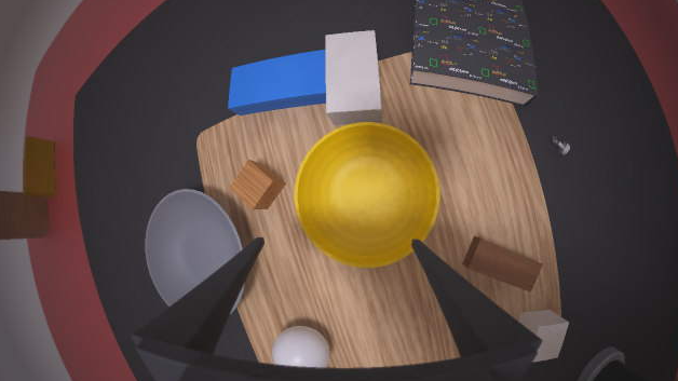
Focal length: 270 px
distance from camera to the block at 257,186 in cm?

23.5

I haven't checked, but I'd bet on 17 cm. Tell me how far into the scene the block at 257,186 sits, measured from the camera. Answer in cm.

23.5

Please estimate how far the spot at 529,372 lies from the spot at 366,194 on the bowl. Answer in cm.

29.9

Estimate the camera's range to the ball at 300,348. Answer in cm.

20.5

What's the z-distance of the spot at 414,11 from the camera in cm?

25.2

